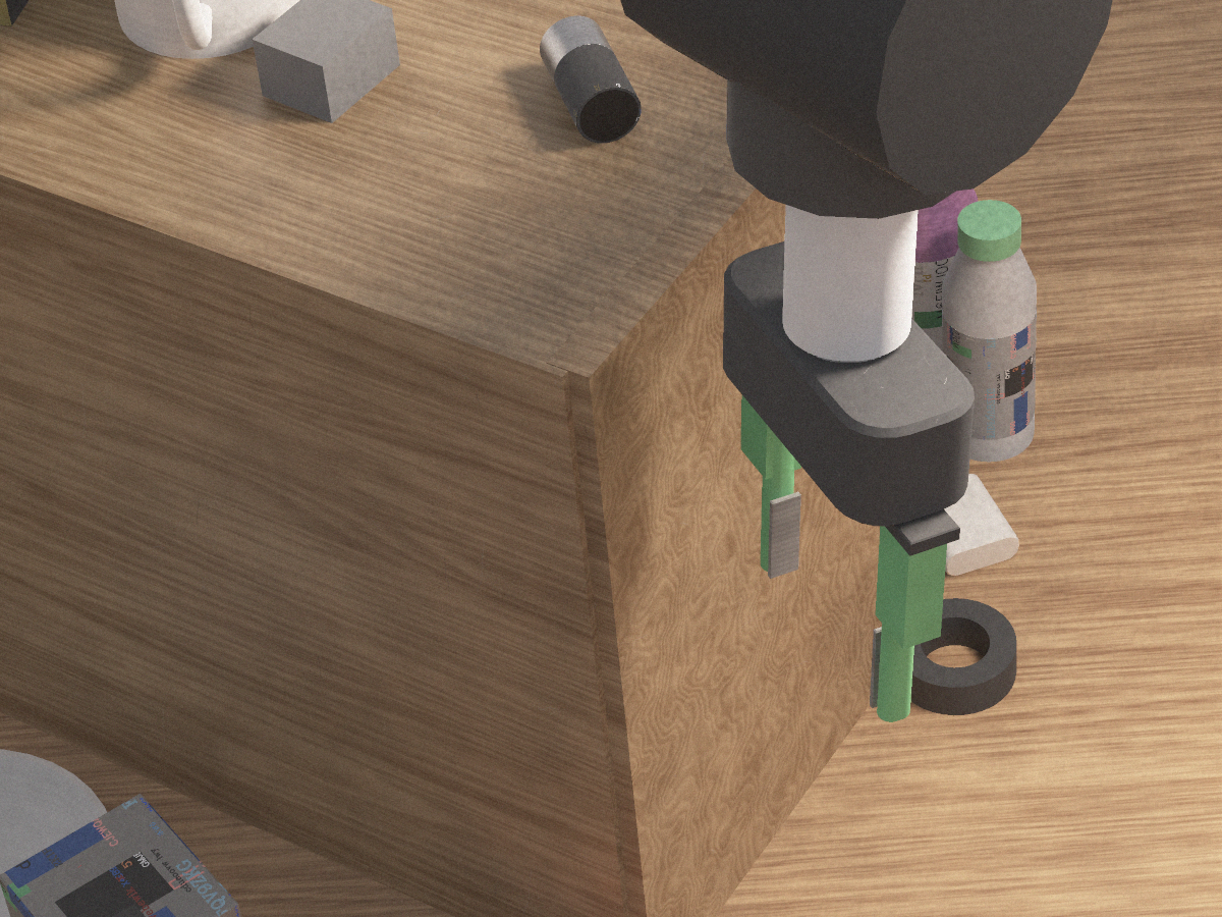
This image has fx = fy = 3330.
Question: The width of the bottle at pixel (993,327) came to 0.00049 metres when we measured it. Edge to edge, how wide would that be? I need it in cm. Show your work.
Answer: 0.00049 metres can't be right, so I'll go by the picture.
Depth ≈ 160.3 cm
Opposite edges: (942, 330), (1036, 330)
Size in the image = 1036 - 942 = 94 px
True size = depth × size in the image / focal length = 160.3 × 94 / 3330 = 4.5 cm
